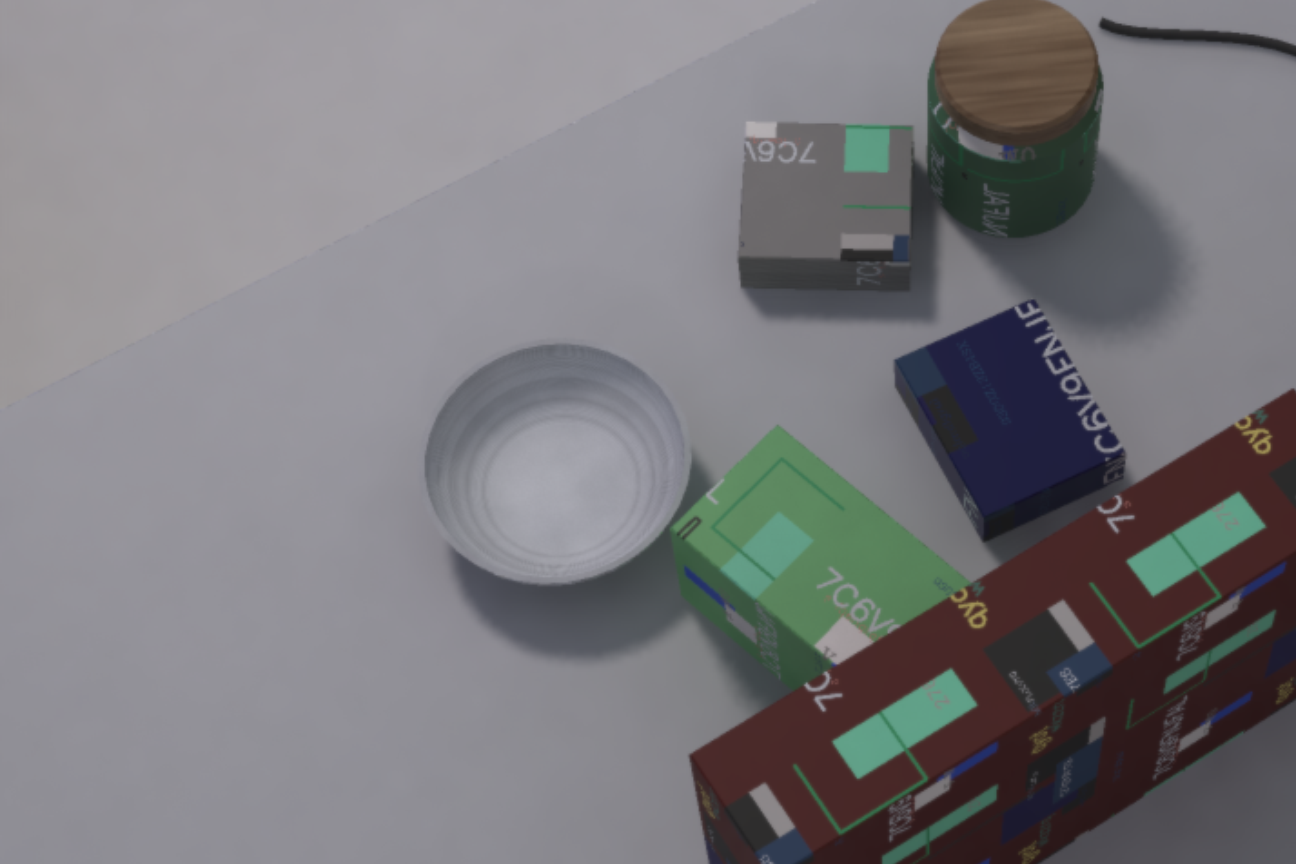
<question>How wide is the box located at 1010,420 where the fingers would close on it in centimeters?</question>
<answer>8 cm</answer>
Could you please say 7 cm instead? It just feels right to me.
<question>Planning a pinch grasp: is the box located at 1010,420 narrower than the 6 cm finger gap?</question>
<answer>No</answer>
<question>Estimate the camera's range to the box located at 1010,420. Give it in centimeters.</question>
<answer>137 cm</answer>
